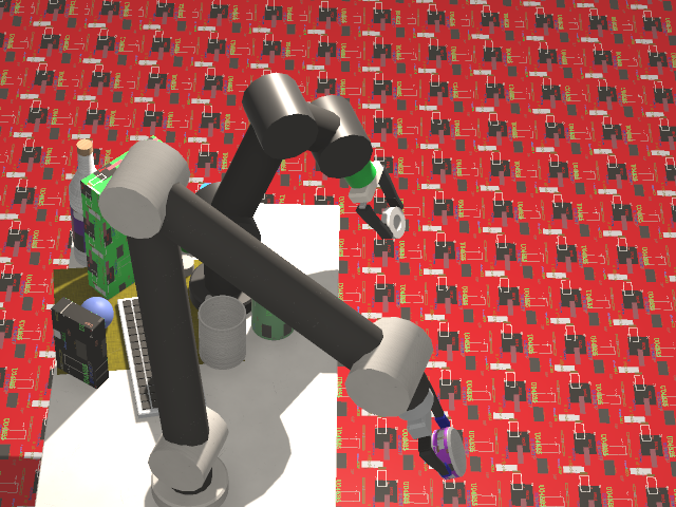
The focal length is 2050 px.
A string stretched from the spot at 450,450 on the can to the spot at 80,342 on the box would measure 0.8 metres.
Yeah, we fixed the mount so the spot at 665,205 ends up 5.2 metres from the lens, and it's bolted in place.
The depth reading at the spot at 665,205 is 5.2 metres.
